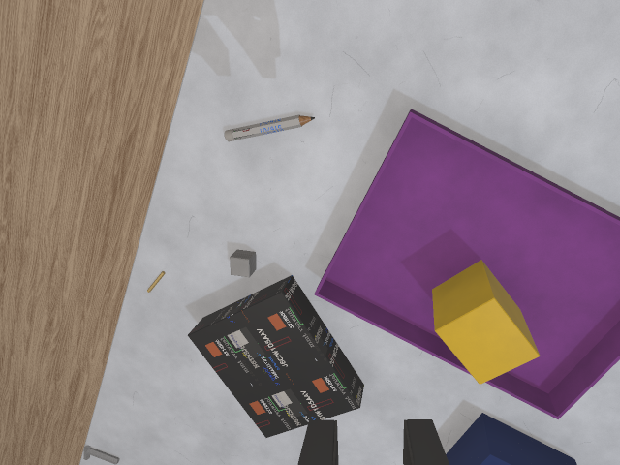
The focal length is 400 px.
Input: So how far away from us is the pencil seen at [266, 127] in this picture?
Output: 37.8 centimetres
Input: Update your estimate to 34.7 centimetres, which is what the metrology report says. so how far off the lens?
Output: 34.7 centimetres
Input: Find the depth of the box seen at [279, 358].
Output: 40.4 centimetres
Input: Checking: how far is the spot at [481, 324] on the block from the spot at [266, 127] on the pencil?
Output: 23.5 centimetres
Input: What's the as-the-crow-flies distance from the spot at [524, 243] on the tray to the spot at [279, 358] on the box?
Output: 25.3 centimetres
